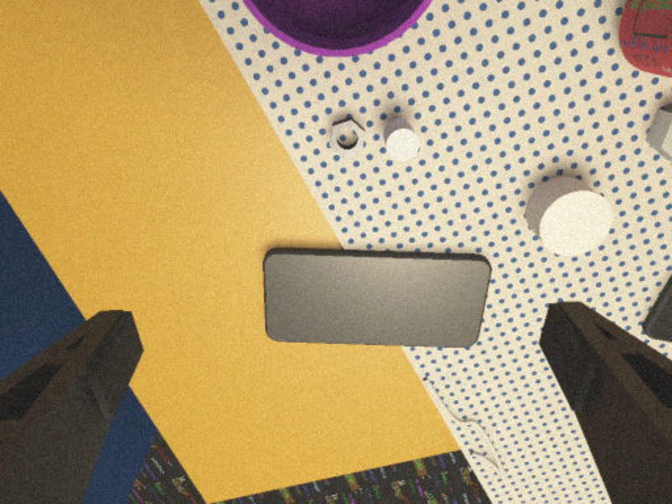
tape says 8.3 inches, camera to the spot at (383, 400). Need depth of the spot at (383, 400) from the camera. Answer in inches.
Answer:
8.3 inches
